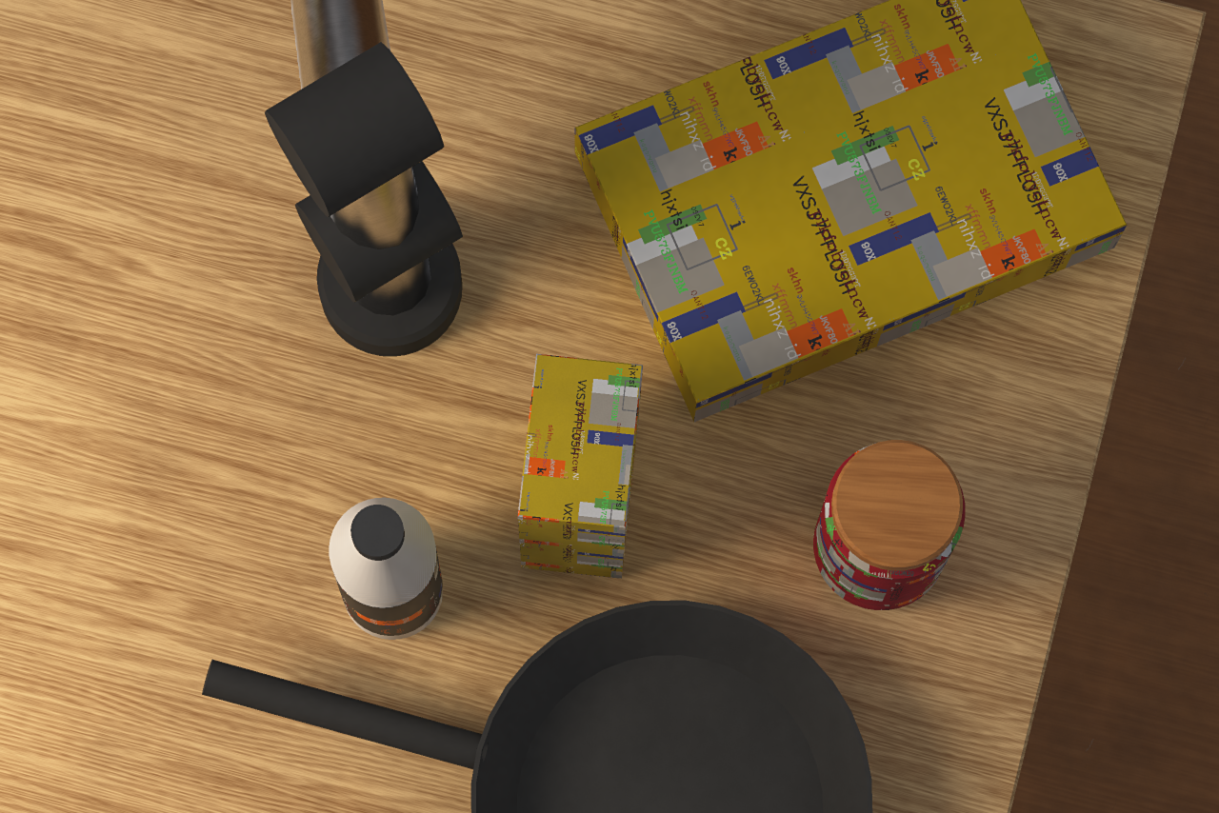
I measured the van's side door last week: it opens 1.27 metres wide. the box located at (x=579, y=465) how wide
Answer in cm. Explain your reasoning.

Depth ≈ 216.1 cm
Edge pixels: (523, 460), (632, 471)
Size in the image = √((632 - 523)² + (471 - 460)²) = 110 px
Focal length ≈ 3760 px
Actual size = depth × size in the image / focal length = 216.1 × 110 / 3760 = 6.3 cm
